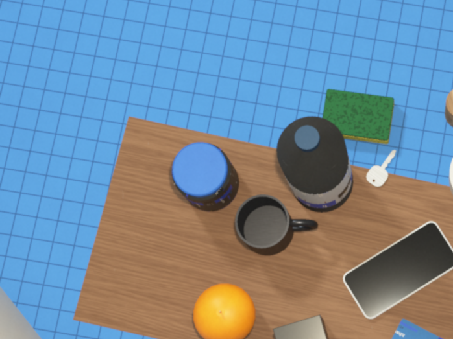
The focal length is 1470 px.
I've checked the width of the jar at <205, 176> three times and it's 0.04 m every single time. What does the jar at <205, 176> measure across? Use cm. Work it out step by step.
True size ≈ 4.0 cm (given)
Answer: 4.0 cm
